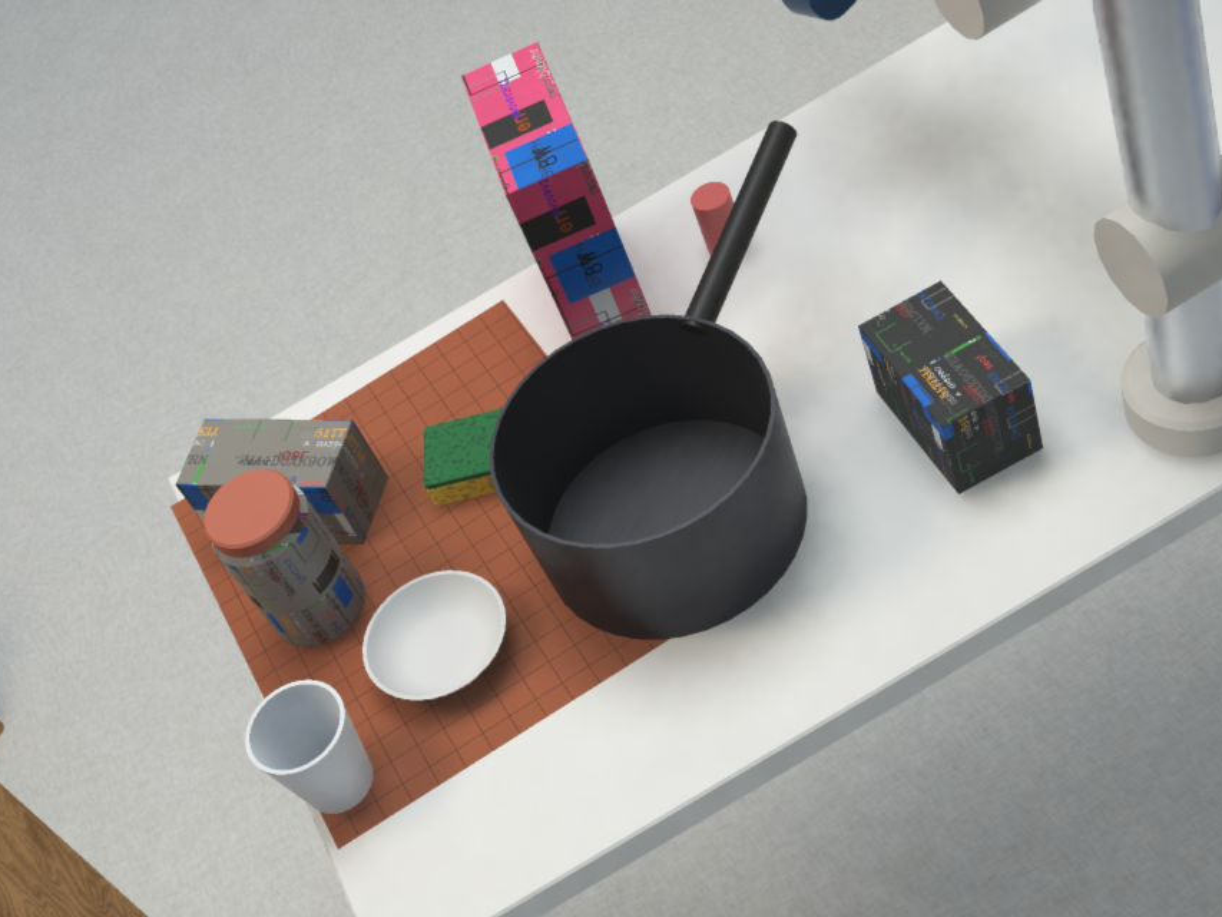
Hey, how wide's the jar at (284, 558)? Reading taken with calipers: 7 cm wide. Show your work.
True span = 7.0 cm, as given
No estimate is needed, so the answer is 7.0 cm.
